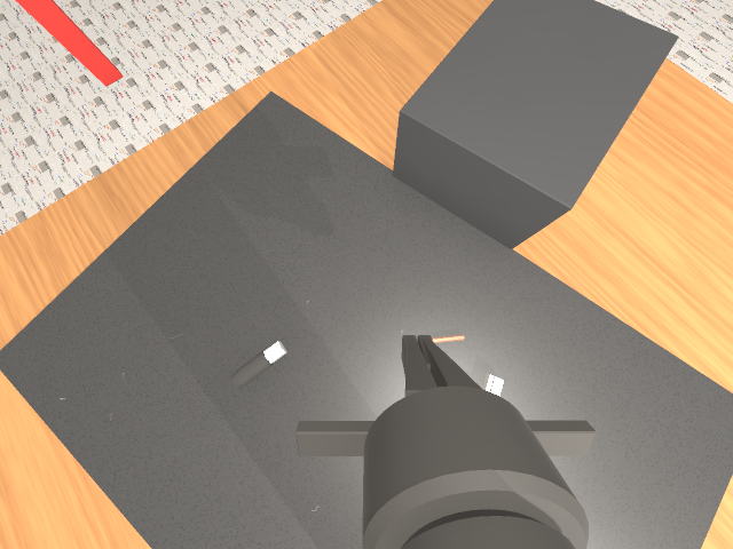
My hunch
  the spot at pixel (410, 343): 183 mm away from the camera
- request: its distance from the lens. approximately 149 mm
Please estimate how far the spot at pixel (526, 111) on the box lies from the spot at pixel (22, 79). approximately 2362 mm
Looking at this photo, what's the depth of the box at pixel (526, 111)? approximately 195 mm
